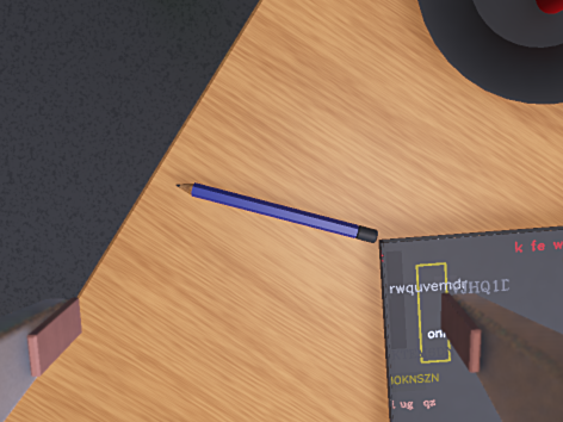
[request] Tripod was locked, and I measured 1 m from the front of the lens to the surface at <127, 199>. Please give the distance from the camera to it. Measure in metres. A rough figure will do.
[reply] 1 m, going by the figure you gave.
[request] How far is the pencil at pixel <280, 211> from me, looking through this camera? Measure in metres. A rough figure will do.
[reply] 0.28 m.
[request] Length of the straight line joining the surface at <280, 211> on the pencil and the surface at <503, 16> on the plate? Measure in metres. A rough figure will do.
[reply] Straight line: 0.15 m.
